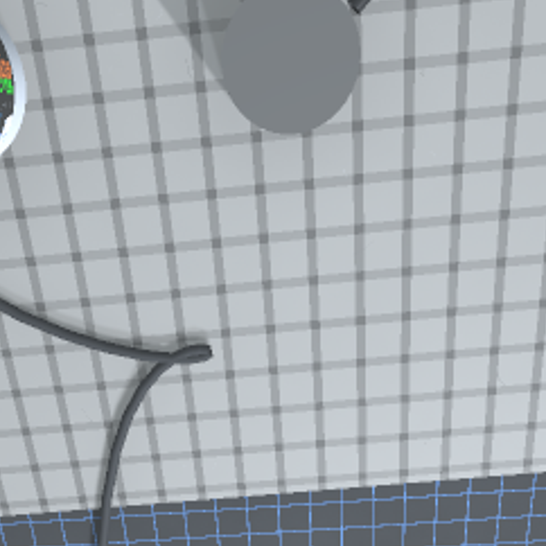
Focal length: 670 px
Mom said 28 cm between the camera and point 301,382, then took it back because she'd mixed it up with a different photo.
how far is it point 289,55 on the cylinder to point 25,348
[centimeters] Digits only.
16

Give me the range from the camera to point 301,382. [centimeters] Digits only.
29.9

